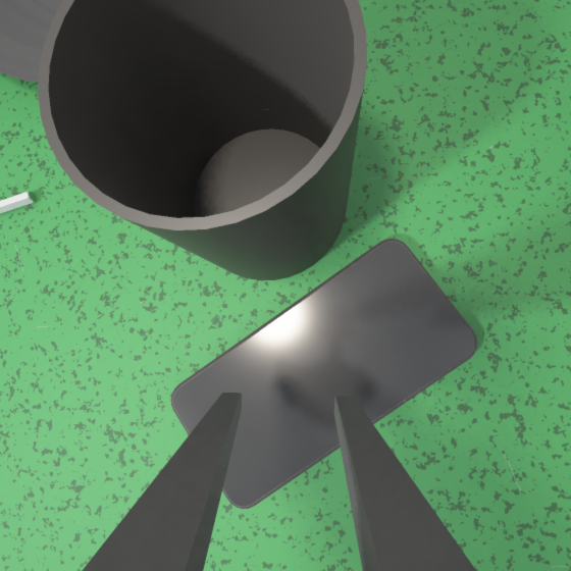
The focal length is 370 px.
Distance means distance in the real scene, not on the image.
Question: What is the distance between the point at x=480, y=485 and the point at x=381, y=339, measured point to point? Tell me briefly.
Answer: I'd say 82 millimeters.

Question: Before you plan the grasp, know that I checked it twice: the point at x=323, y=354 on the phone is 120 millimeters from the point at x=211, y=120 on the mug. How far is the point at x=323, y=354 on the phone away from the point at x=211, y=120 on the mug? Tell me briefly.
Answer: 120 millimeters, going by the figure you gave.

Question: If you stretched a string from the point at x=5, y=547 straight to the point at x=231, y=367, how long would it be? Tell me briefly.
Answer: I get 153 millimeters.

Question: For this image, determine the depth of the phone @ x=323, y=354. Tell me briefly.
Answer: 173 millimeters from the camera.

